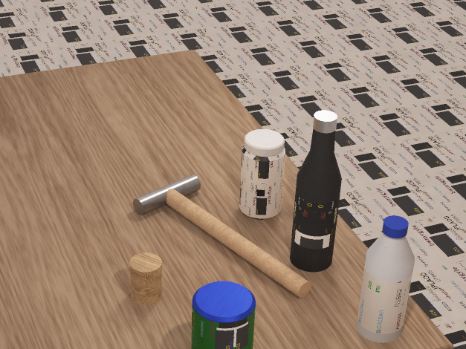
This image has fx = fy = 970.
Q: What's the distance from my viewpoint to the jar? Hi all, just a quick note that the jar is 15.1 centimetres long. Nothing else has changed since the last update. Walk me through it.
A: Real span: about 15.1 cm (given)
Edges: (260, 219), (264, 129)
Span in pixels = sqrt((264 - 260)^2 + (219 - 129)^2) = 90 px
Distance = focal length * real span / span in pixels = 970 * 15.1 / 90 = 162.7 cm
